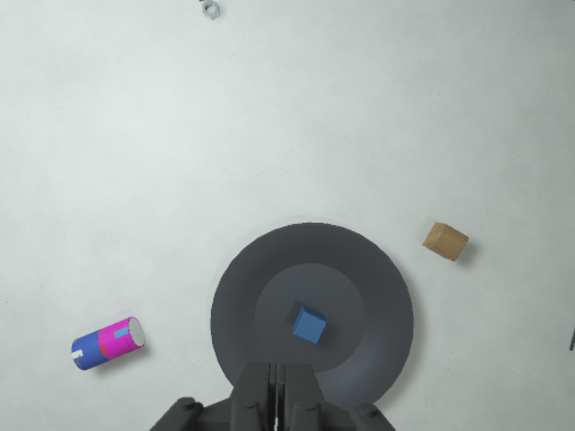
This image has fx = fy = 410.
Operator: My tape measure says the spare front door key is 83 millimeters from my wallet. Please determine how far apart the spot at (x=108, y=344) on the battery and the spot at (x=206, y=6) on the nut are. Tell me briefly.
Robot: 350 millimeters
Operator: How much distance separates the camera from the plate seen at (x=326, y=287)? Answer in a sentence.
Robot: It's about 430 millimeters away.
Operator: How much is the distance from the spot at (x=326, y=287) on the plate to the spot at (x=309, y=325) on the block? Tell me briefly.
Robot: 44 millimeters or so.
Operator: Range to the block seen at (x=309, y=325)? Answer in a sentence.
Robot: The block seen at (x=309, y=325) sits about 405 millimeters away.
